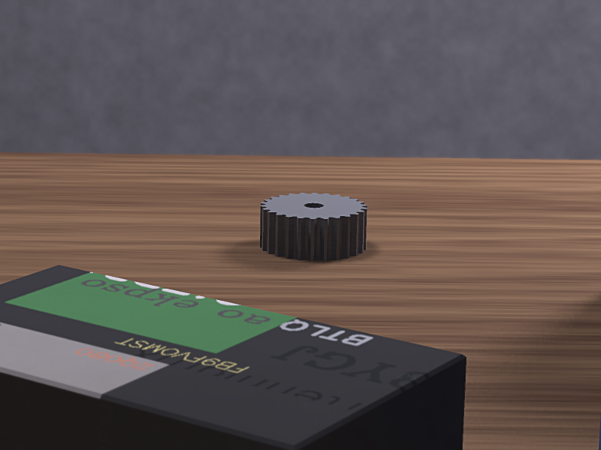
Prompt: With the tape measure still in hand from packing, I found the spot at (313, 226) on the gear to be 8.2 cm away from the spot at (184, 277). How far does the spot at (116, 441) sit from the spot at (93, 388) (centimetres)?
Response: 1.7 cm.

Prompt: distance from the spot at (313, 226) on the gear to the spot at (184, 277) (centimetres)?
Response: 8.2 cm.

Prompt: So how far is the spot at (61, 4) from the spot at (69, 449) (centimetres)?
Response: 468.4 cm.

